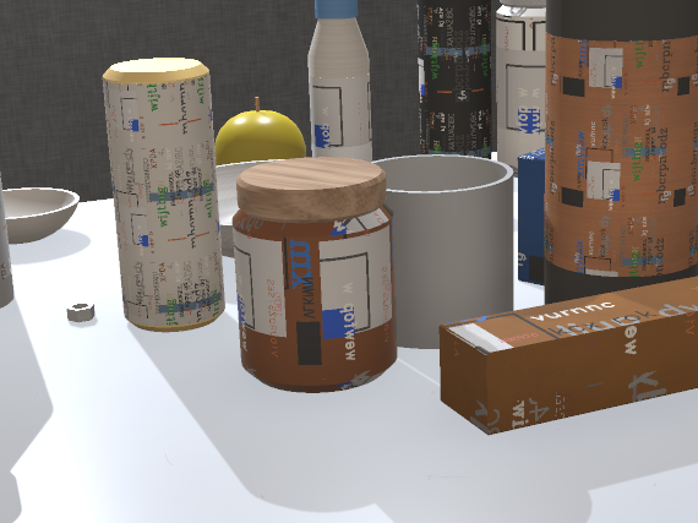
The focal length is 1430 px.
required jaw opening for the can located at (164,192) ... 5 cm
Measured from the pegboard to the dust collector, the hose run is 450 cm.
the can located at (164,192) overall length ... 14 cm
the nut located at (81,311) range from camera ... 75 cm
